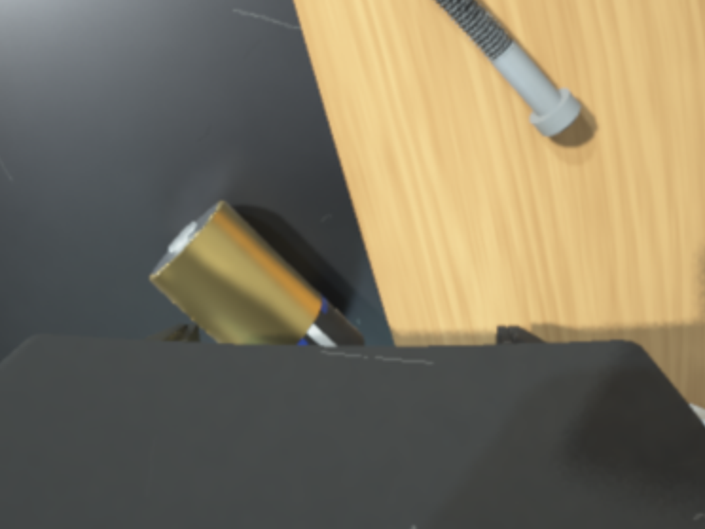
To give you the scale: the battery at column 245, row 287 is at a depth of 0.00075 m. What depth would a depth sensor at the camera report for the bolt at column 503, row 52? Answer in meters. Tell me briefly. The depth is 0.122 m.
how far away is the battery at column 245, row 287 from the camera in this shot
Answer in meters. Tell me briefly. Roughly 0.127 m. The 0.00075 m figure must have the wrong number or unit.
